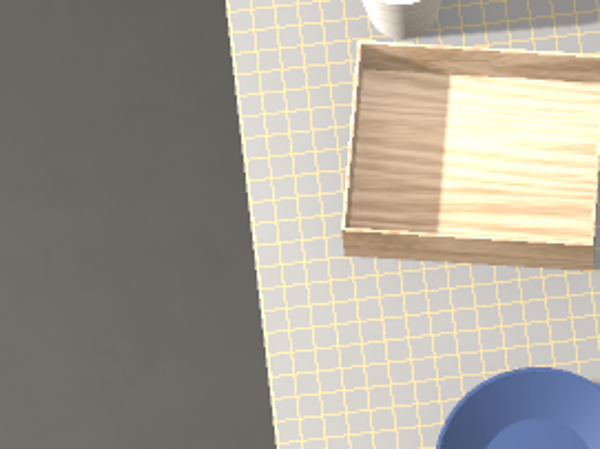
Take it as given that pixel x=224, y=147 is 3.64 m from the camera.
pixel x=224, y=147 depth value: 3.64 m
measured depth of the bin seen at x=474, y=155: 3.06 m
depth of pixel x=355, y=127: 3.05 m
